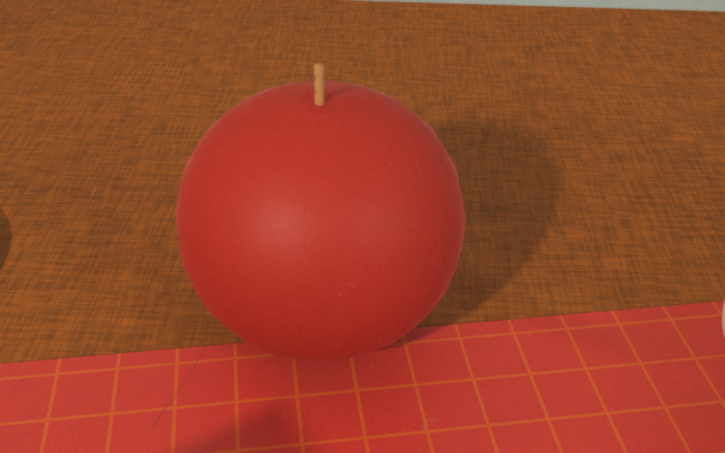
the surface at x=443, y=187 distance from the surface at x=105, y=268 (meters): 0.123
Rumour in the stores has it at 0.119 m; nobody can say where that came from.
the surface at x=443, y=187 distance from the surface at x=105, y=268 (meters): 0.123
